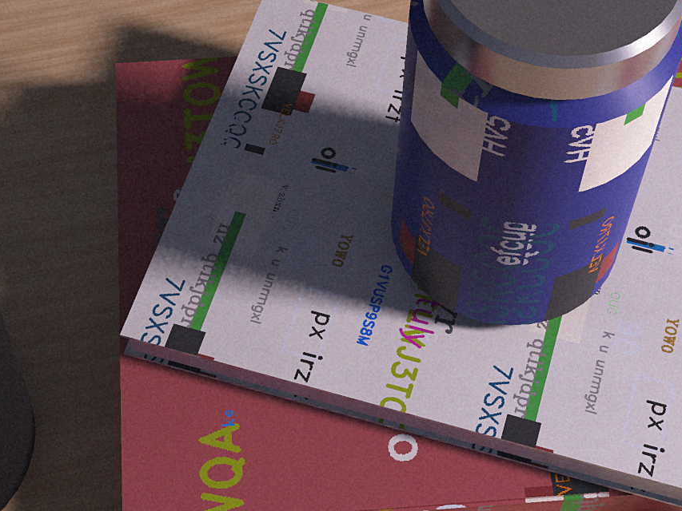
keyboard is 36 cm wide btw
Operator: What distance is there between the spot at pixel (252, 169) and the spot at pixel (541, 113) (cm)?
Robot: Approximately 13.3 cm.
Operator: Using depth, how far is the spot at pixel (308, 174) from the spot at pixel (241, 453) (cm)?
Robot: Approximately 8.8 cm.
